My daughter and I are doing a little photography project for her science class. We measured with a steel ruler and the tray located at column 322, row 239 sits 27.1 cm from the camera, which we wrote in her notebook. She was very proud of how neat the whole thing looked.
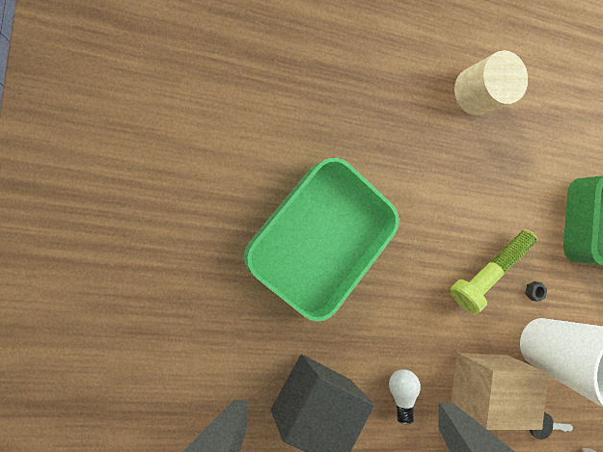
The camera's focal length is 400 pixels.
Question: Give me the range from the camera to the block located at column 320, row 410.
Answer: The distance from the camera to the block located at column 320, row 410 is 23.1 cm.

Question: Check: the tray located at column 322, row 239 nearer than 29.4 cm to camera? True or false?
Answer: true

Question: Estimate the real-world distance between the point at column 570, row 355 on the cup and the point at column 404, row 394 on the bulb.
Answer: Going straight from the point at column 570, row 355 on the cup to the point at column 404, row 394 on the bulb covers 11.4 cm.

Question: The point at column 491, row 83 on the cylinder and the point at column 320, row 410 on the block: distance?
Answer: The point at column 491, row 83 on the cylinder and the point at column 320, row 410 on the block are 23.7 cm apart.

